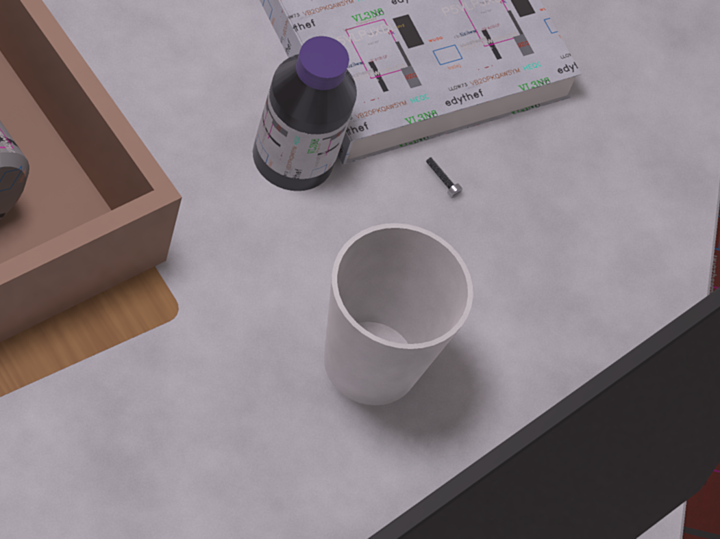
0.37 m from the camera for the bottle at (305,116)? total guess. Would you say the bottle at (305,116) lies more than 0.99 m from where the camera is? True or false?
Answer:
true
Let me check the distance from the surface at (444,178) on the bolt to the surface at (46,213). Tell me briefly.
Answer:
Somewhere around 0.25 m.
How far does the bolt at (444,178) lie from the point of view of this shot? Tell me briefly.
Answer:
Around 1.67 m.
